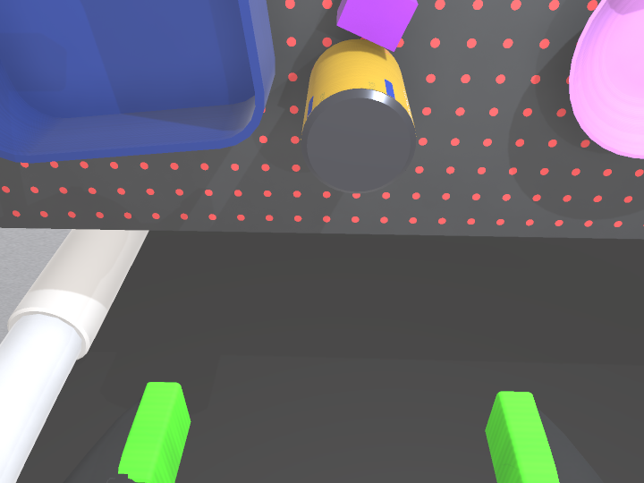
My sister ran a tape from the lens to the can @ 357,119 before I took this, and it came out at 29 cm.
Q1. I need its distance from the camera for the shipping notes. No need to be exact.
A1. 29 cm.

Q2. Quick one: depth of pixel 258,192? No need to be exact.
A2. ~44 cm.

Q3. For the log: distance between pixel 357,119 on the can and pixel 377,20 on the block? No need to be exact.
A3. ~7 cm.

